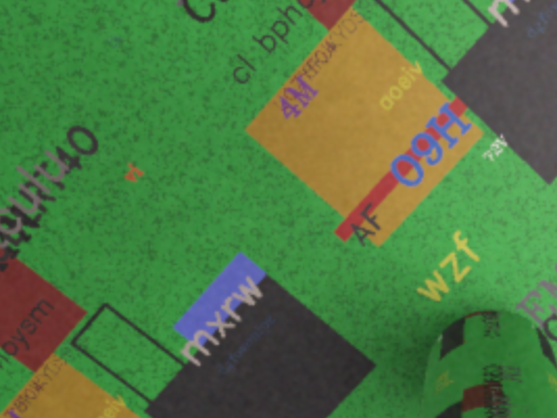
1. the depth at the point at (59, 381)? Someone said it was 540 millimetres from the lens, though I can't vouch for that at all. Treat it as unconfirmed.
I'd say 333 millimetres.
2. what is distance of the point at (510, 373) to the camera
It's 216 millimetres away.
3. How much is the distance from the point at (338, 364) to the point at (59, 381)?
My estimate is 112 millimetres.
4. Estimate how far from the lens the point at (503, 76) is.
The depth is 266 millimetres.
